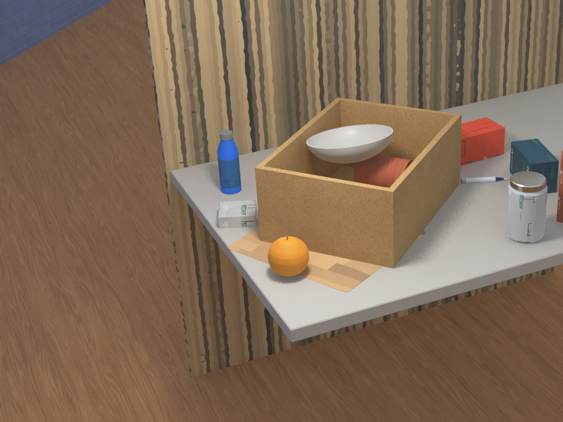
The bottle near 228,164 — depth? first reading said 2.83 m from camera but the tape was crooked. ~2.33 m
